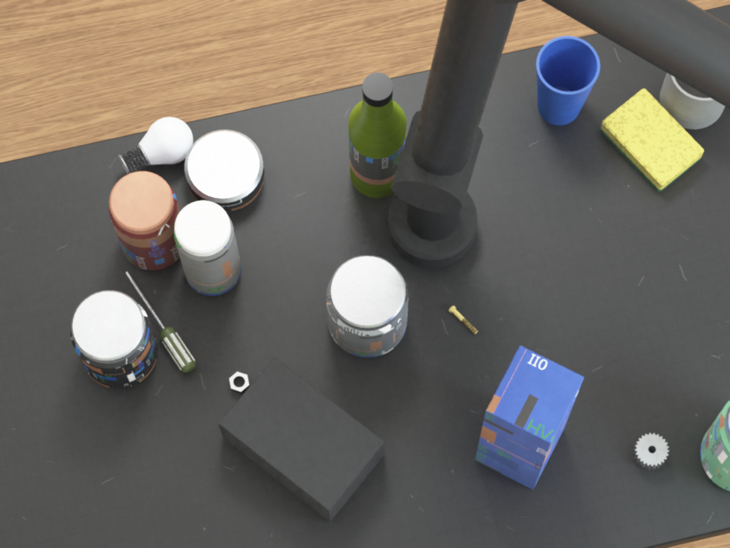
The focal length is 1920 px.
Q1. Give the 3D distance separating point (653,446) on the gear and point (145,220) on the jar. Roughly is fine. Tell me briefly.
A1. roughly 2 feet

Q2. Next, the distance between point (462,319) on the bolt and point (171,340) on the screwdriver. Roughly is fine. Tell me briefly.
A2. I'd say 1 foot.

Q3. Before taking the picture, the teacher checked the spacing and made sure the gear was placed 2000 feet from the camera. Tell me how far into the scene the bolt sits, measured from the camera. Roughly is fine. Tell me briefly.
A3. I'd estimate 7 feet.

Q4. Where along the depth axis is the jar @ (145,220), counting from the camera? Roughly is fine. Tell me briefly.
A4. The camera is 6 feet from the jar @ (145,220).

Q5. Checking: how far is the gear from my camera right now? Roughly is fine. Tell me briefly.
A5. Roughly 7 feet. The 2000 feet figure must have the wrong number or unit.

